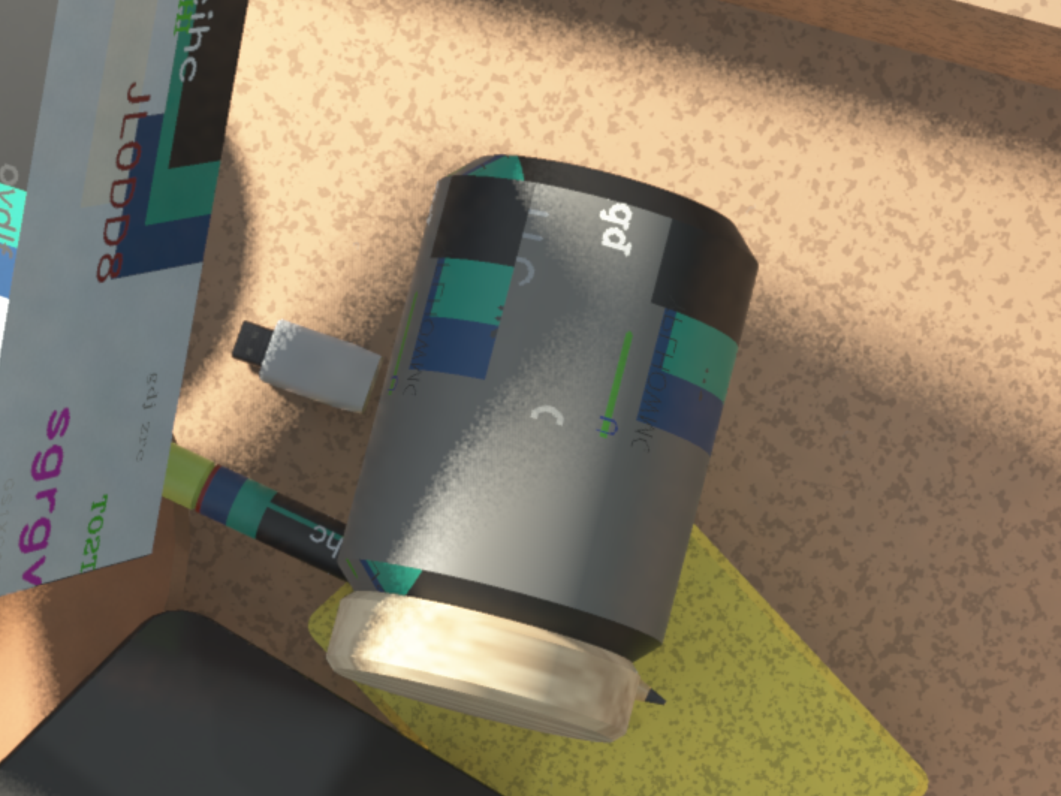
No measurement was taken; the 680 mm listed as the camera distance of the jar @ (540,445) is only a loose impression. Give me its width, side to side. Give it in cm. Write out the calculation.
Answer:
Distance ≈ 98.3 cm
Edges: (379, 401), (703, 486)
Size in pixels = √((703 - 379)² + (486 - 401)²) = 335 px
Focal length ≈ 5260 px
Actual size = distance × size in pixels / focal length = 98.3 × 335 / 5260 = 6.3 cm
